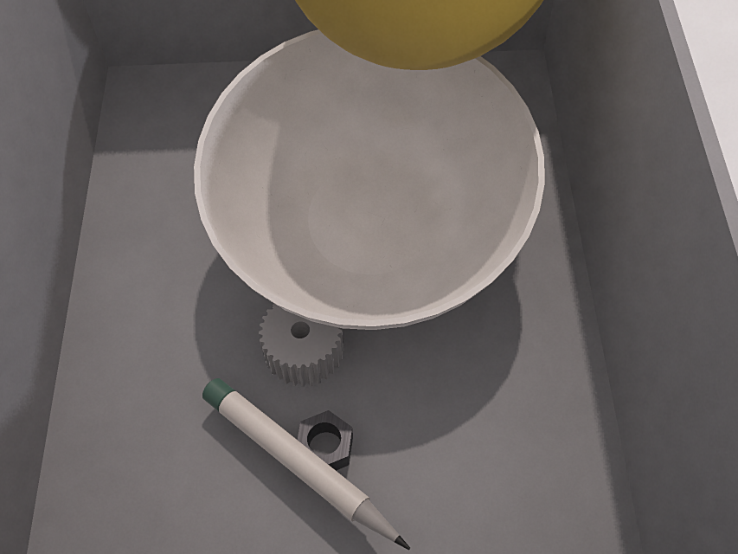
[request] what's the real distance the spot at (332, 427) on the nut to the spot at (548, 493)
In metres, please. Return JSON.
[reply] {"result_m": 0.11}
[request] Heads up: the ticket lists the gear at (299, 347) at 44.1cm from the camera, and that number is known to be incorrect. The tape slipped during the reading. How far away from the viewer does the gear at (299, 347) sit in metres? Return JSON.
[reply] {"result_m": 0.429}
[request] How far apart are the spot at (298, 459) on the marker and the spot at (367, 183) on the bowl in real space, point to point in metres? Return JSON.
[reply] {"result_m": 0.165}
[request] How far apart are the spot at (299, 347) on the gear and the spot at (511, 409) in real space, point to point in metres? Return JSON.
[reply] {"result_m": 0.112}
